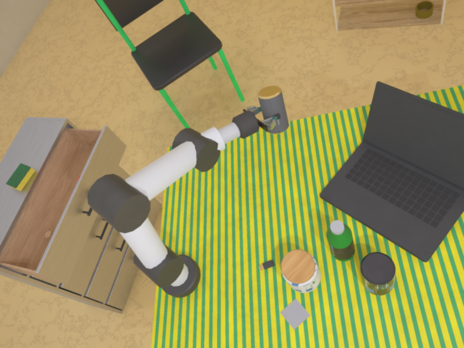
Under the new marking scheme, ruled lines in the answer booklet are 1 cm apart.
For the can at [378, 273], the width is 7 cm.
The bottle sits 90.5 cm from the camera.
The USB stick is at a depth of 105.9 cm.
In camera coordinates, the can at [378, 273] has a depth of 86.5 cm.
